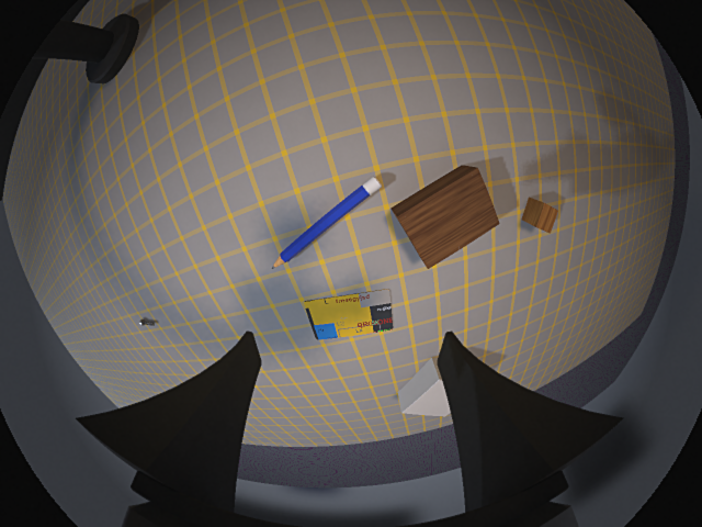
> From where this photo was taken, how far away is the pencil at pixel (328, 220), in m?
~0.184 m.
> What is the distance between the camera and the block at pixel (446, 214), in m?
~0.165 m.
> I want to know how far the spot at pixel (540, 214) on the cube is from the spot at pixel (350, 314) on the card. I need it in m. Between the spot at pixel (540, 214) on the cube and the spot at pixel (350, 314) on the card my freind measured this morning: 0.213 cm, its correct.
I think there's been a mix-up: it looks like 0.213 m, not 0.213 cm.
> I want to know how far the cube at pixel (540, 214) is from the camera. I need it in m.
~0.166 m.
